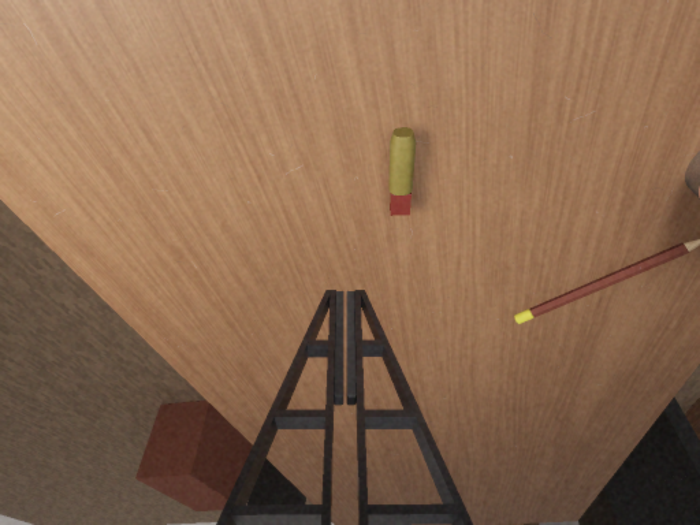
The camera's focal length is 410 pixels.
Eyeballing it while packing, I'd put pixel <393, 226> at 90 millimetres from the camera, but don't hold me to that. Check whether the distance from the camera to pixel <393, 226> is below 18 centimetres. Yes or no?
no
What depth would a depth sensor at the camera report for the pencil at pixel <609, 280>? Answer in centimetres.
about 31.7 centimetres
